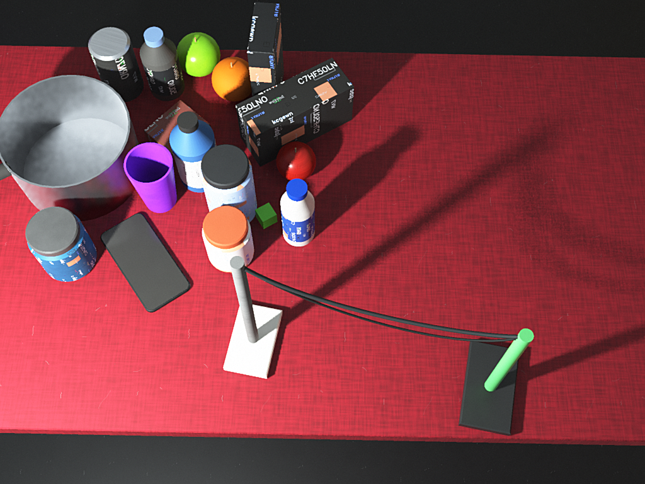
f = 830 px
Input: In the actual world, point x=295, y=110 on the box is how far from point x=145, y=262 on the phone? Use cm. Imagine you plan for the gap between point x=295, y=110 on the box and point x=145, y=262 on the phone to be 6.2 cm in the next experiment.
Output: 32.9
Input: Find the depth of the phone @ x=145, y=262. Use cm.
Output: 126.5
